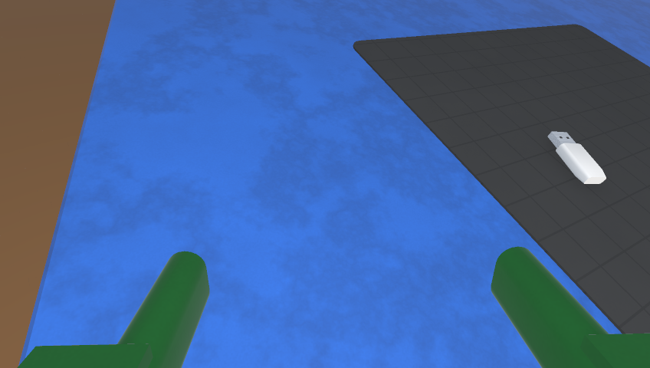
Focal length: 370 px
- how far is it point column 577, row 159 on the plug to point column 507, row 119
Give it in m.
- 0.048m
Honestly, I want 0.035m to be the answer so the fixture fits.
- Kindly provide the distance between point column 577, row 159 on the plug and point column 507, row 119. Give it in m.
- 0.048m
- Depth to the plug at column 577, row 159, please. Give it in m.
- 0.217m
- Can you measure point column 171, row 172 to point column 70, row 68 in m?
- 1.436m
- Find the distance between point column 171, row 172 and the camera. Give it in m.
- 0.162m
